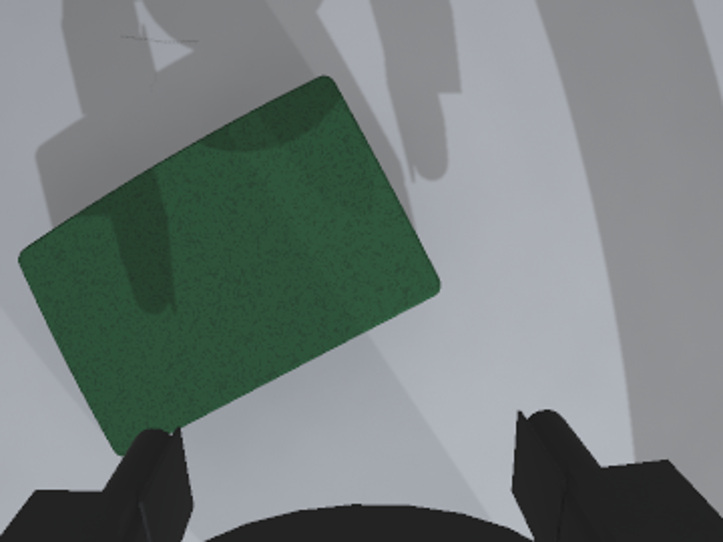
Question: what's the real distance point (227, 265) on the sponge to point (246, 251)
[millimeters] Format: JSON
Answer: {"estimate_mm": 7}

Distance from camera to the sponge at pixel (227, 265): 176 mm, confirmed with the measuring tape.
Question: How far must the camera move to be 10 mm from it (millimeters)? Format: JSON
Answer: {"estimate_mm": 166}

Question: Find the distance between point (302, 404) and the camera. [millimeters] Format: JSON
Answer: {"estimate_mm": 209}

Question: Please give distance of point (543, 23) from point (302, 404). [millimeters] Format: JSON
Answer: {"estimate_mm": 162}

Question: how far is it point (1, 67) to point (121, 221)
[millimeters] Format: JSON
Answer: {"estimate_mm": 101}

